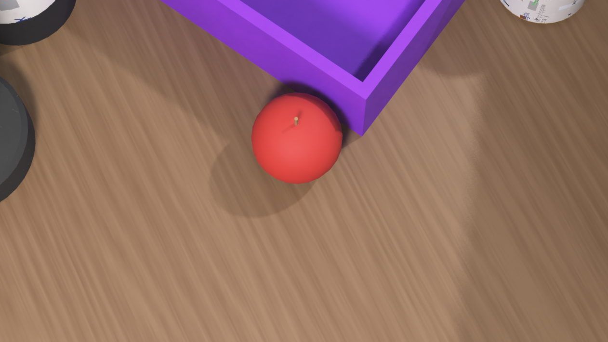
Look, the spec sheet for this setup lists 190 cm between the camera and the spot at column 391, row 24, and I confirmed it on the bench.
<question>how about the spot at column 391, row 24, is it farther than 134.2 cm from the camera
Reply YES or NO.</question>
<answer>YES</answer>
